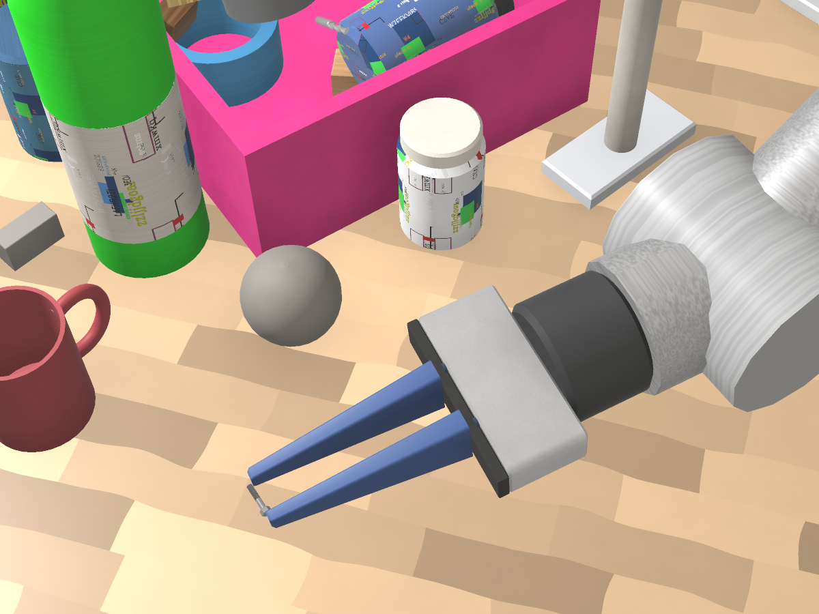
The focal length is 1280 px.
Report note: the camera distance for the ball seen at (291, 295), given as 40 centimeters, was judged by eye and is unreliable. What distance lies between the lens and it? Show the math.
Actual span ~ 6.8 cm
Edge pixels: (239, 295), (341, 295)
Span in pixels = 341 - 239 = 102 px
Depth = focal length * actual span / span in pixels = 1280 * 6.8 / 102 = 85.3 cm
